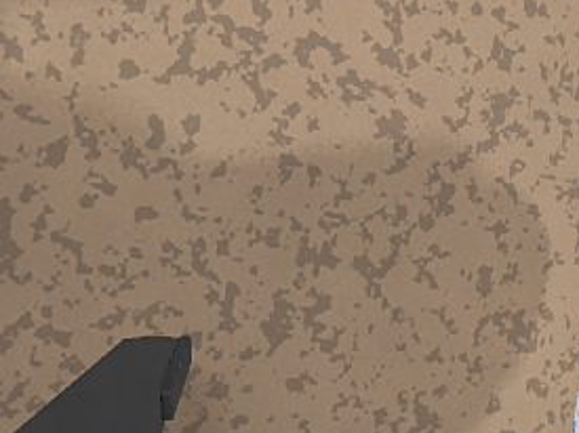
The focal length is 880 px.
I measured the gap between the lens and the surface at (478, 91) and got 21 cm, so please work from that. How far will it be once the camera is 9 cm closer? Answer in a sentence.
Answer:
That would be 12 cm.
